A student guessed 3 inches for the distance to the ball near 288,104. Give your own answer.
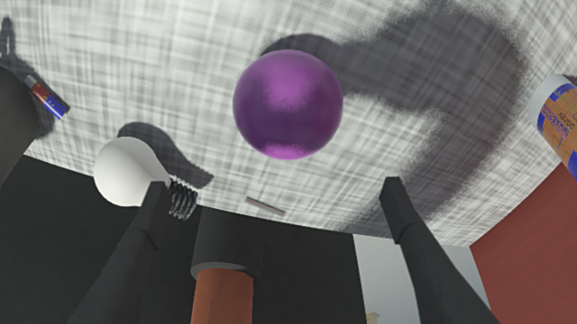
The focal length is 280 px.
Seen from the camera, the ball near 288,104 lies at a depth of 4 inches.
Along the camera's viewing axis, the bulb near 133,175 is 6 inches out.
